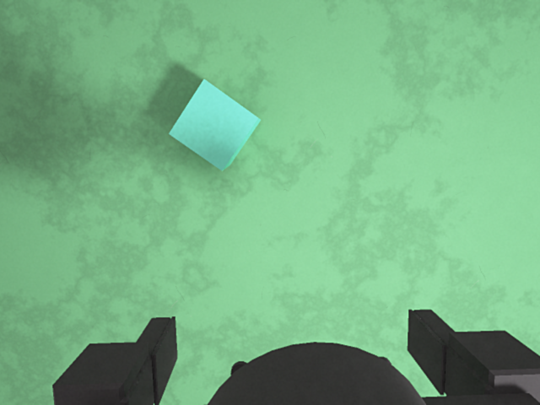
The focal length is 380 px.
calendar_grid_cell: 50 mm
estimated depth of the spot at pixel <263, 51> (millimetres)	276
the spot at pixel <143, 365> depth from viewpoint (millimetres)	113
